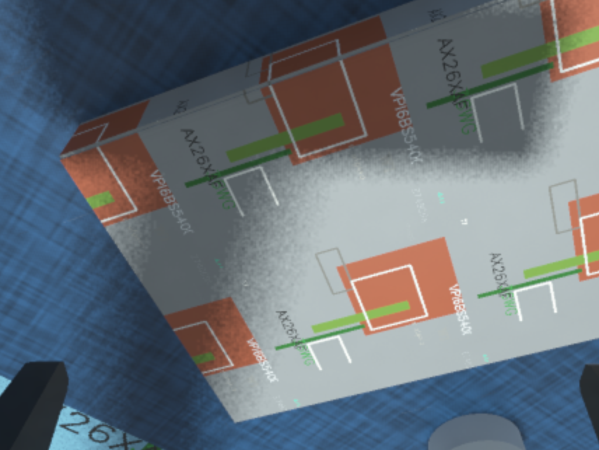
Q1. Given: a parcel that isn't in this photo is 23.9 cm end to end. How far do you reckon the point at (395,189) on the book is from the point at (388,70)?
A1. 4 cm

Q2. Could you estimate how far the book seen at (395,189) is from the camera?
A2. That's 19.8 cm.

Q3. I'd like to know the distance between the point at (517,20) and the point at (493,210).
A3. It's about 6.1 cm.

